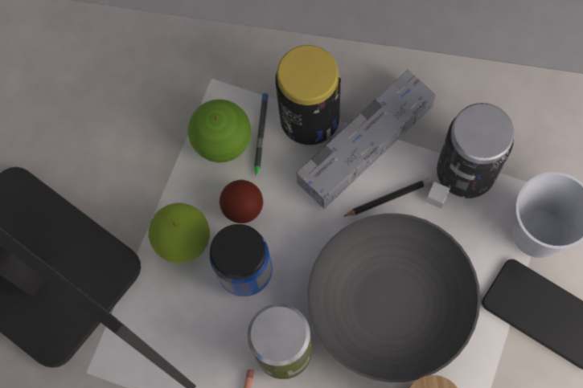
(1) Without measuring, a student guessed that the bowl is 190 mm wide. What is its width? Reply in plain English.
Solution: Measured across, the bowl comes to 197 mm.
